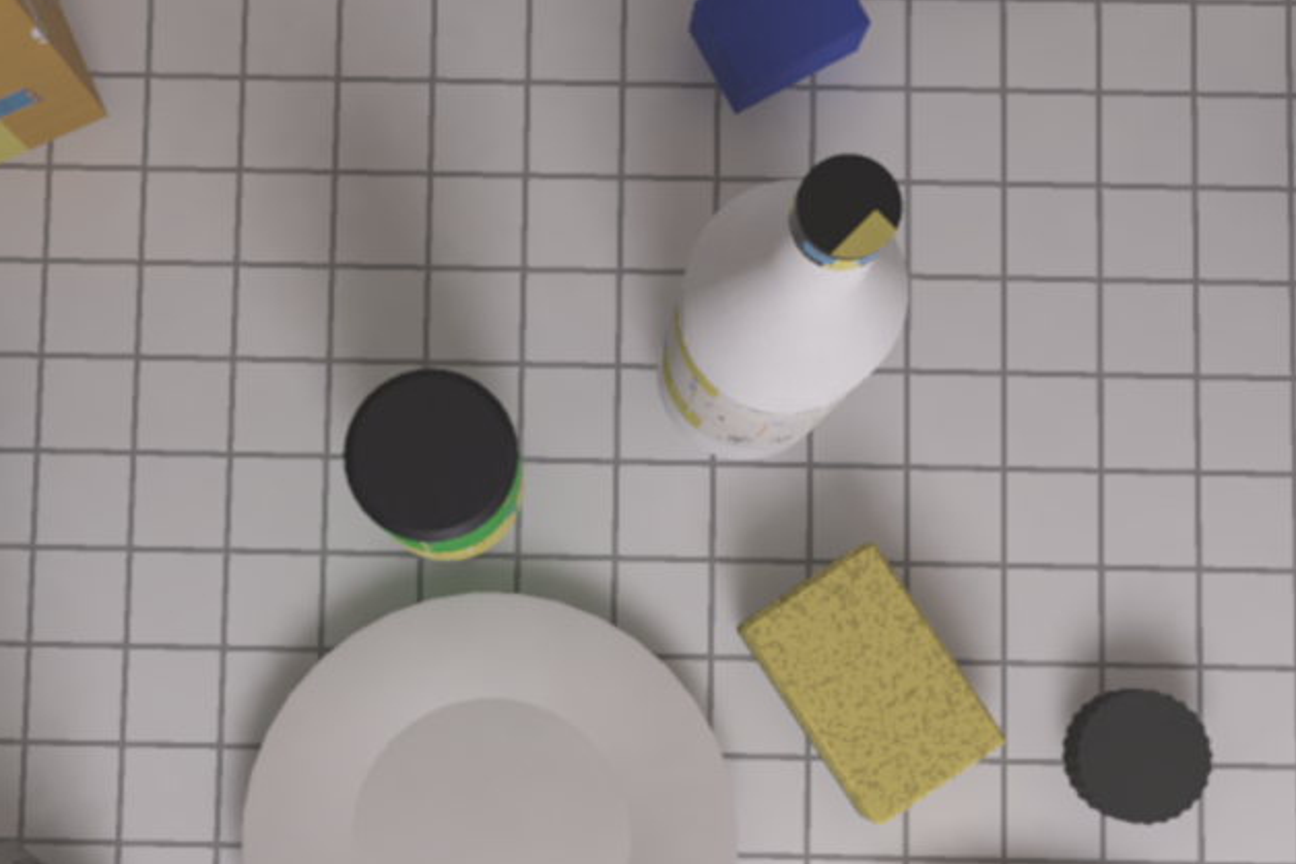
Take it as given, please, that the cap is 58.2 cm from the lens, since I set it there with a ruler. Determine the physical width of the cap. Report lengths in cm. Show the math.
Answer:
Distance from the camera = 58.2 cm (from the question)
Edges: (1061, 756), (1212, 756)
Apparent size = 1212 − 1061 = 151 px
Focal length ≈ 1880 px
Physical size = distance from the camera × apparent size ÷ focal length = 58.2 × 151 ÷ 1880 = 4.7 cm
